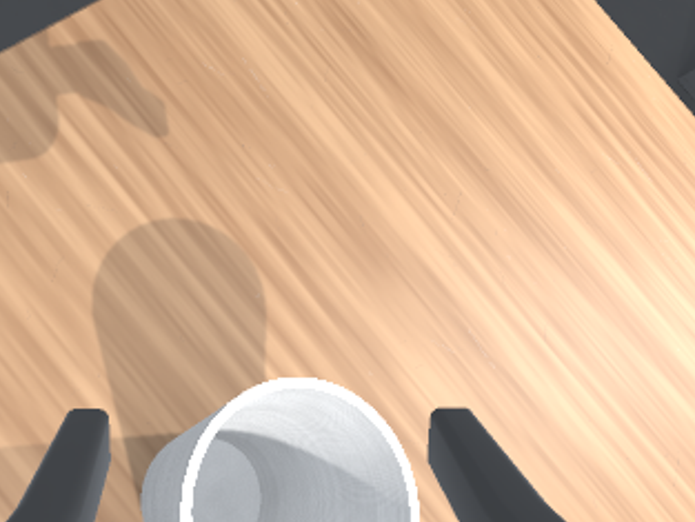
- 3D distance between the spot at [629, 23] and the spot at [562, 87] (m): 1.368
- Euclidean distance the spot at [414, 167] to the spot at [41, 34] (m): 0.2
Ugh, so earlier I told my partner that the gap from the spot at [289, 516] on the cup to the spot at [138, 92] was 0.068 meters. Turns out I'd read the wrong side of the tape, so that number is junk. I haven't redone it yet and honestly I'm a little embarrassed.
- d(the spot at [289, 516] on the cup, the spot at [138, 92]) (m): 0.197
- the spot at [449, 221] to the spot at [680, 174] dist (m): 0.183
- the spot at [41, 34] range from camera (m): 0.308
